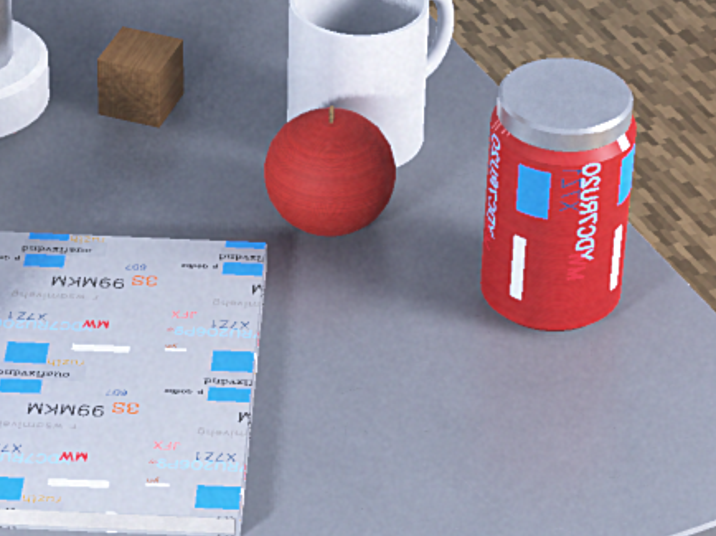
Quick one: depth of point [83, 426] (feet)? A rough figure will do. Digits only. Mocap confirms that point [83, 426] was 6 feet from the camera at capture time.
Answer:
6
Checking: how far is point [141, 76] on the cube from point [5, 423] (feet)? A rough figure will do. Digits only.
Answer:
1
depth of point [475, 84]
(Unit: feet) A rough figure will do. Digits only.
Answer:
7
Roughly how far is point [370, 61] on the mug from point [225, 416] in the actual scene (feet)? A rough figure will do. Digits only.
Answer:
1
